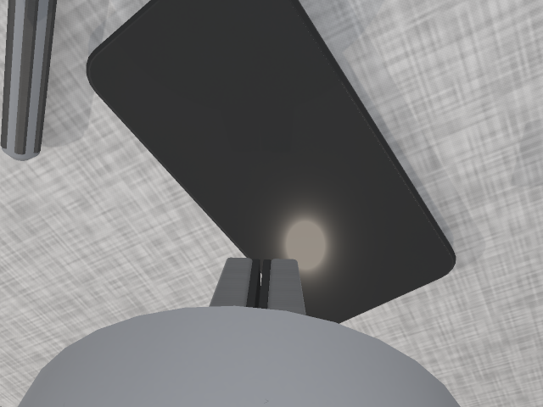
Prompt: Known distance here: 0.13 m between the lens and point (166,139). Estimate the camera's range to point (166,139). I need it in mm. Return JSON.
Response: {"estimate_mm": 130}

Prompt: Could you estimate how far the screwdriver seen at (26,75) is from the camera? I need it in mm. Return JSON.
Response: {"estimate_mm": 118}

